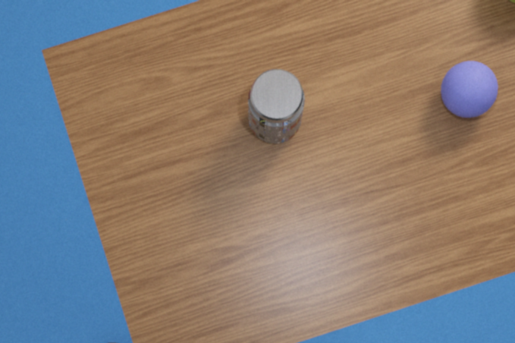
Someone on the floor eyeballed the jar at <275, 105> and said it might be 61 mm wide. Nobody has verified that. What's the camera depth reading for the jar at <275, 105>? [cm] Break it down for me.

Real size ≈ 6.2 cm
Edge pixels: (248, 106), (303, 106)
Apparent size = 303 - 248 = 55 px
Focal length ≈ 990 px
Distance from the camera = focal length * real size / apparent size = 990 * 6.2 / 55 = 111.6 cm
